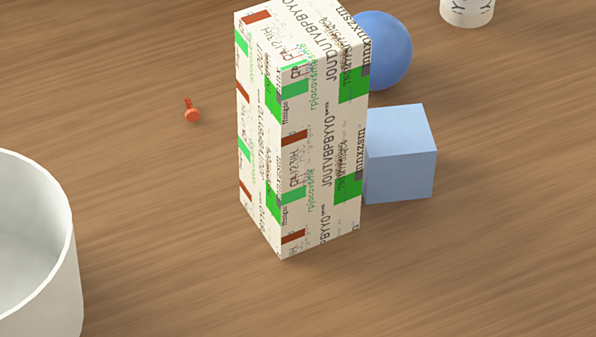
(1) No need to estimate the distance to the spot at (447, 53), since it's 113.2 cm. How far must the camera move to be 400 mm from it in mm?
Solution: That comes to 732 mm.
